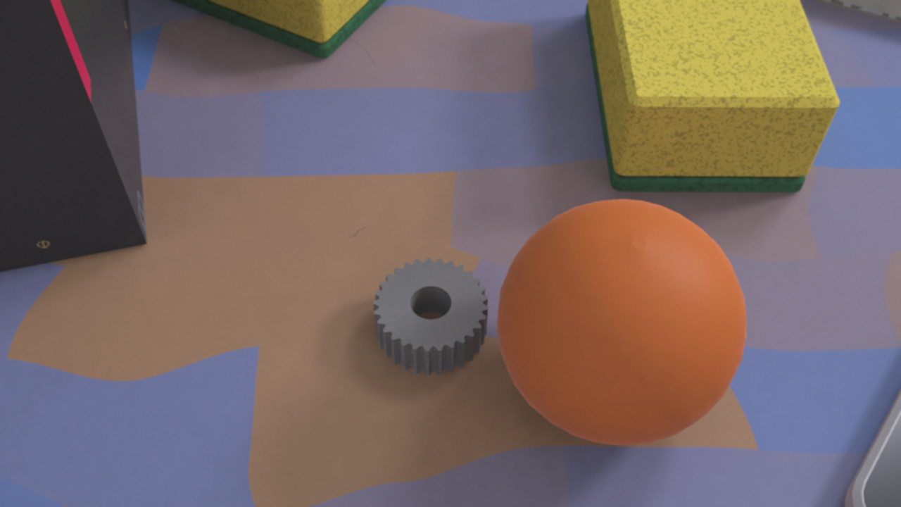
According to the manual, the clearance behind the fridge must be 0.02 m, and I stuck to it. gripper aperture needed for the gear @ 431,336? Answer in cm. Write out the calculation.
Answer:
Depth ≈ 23.3 cm
Edges: (375, 320), (487, 312)
Apparent size = √((487 − 375)² + (320 − 312)²) = 112 px
Focal length ≈ 910 px
Physical size = depth × apparent size / focal length = 23.3 × 112 / 910 = 2.9 cm
